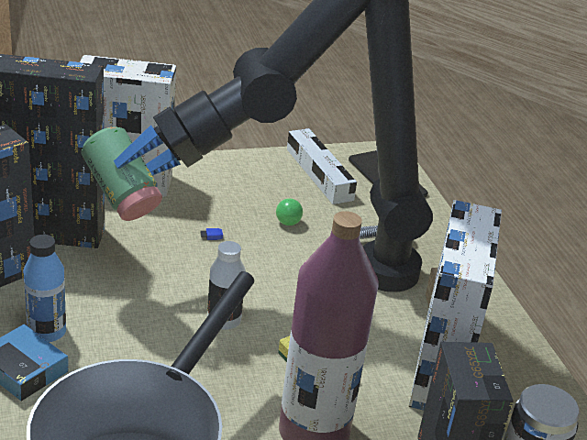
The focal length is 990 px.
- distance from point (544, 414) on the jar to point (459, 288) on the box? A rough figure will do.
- Somewhere around 7 inches.
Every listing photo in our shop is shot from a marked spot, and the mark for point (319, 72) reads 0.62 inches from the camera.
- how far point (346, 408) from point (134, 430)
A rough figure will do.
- Straight line: 10 inches.
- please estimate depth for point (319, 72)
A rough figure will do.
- It looks closer to 157 inches, so I'd double-check that 0.62 inches.
